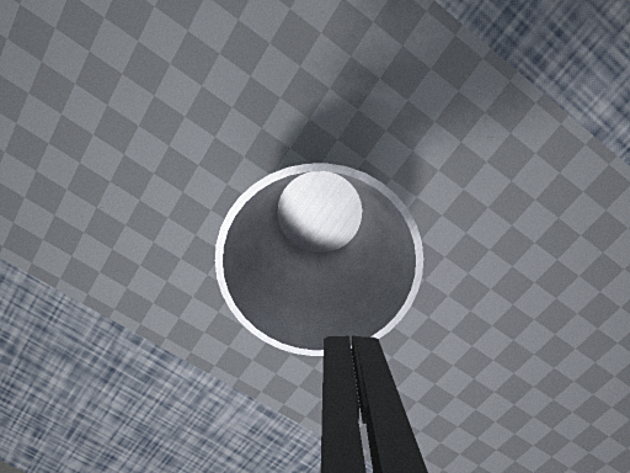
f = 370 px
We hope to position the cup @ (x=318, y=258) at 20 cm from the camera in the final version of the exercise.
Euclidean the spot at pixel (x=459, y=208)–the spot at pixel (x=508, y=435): 19.3 cm
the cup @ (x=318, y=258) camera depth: 23.3 cm
